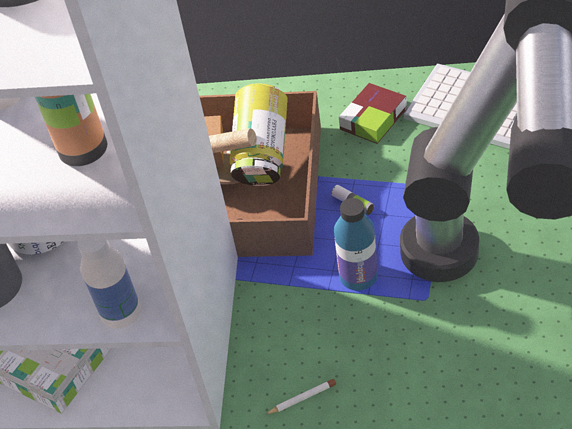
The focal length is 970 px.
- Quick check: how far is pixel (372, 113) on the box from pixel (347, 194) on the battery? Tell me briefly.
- roughly 6.5 inches
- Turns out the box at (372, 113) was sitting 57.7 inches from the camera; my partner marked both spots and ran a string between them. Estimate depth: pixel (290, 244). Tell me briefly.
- Depth: 51.8 inches.
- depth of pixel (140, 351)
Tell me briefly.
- It's 49 inches away.
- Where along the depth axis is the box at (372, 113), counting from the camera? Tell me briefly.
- Depth: 57.7 inches.
